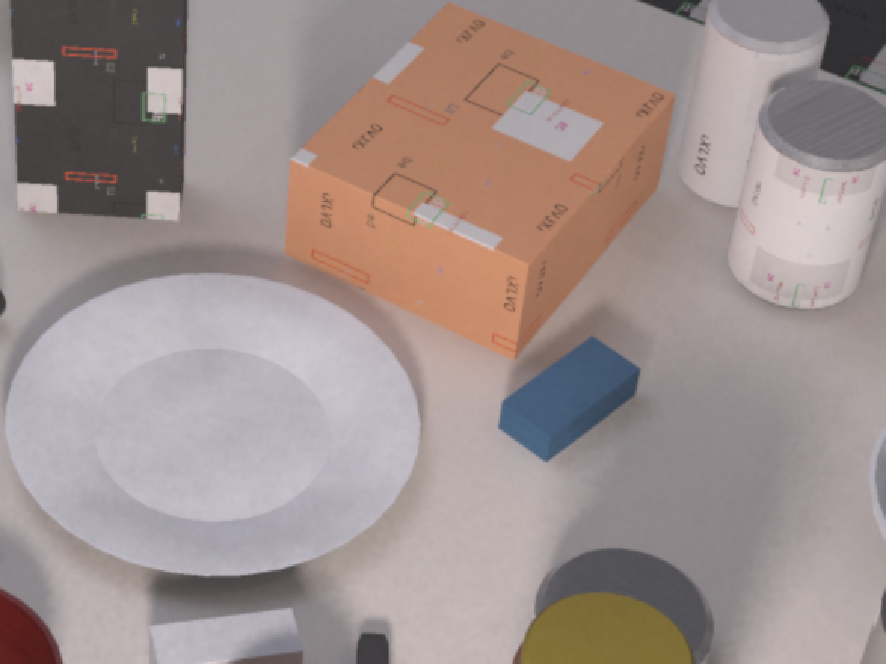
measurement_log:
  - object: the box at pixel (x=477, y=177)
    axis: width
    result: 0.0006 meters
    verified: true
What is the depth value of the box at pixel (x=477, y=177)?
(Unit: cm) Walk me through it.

0.0006 meters can't be right, so I'll go by the picture.
Real span ≈ 17.2 cm
Opposite edges: (340, 108), (615, 237)
Apparent span = √((615 − 340)² + (237 − 108)²) = 304 px
Focal length ≈ 2520 px
Distance from the camera = focal length × real span ÷ apparent span = 2520 × 17.2 ÷ 304 = 142.6 cm
